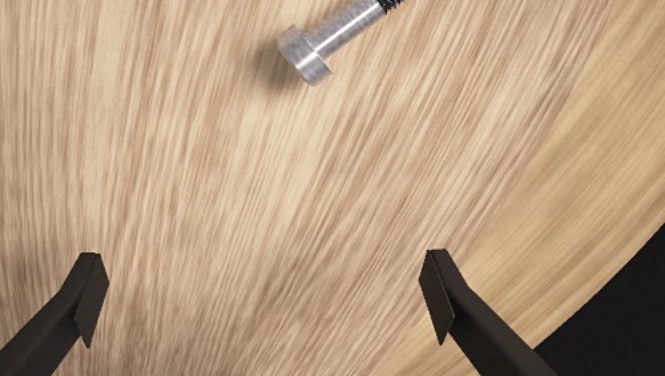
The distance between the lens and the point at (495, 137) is 172 millimetres.
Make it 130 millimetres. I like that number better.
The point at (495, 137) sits 172 millimetres from the camera.
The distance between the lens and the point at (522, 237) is 209 millimetres.
